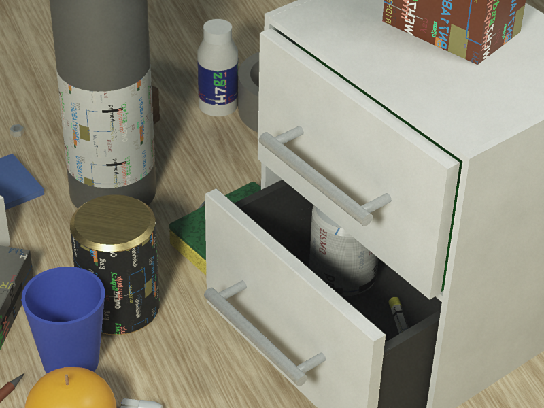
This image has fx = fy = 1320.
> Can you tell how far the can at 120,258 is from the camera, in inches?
Around 44.4 inches
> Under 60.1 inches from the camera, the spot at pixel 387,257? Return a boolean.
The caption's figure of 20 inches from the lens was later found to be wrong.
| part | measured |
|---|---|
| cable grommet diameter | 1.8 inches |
True
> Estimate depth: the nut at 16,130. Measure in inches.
Around 55.4 inches
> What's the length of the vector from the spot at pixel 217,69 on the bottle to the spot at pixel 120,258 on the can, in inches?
Around 13.5 inches
